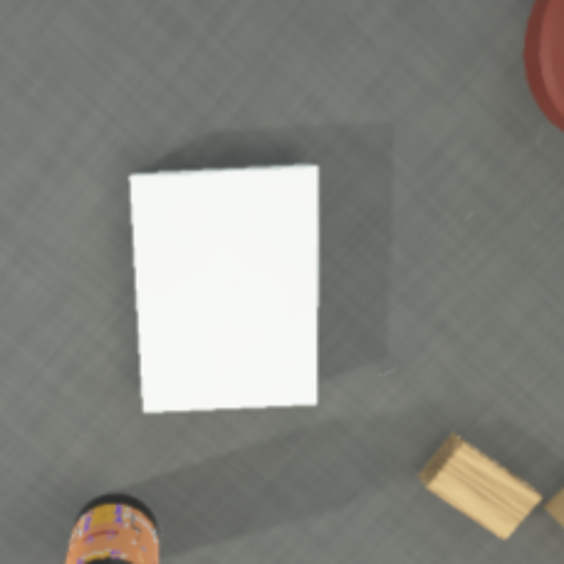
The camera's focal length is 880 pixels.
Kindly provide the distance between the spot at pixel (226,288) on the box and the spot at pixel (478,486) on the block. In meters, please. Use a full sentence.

Measured in 3D, the distance from the spot at pixel (226,288) on the box to the spot at pixel (478,486) on the block is 0.161 m.

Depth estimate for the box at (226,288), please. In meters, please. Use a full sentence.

The box at (226,288) sits 0.392 m from the camera.

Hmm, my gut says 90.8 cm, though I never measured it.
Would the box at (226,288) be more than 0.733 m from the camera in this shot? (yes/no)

no

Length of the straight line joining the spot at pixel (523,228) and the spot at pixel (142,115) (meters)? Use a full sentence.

Measured in 3D, the distance from the spot at pixel (523,228) to the spot at pixel (142,115) is 0.184 m.

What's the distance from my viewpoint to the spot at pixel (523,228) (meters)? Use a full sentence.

Seen from the camera, the spot at pixel (523,228) lies at a depth of 0.438 m.

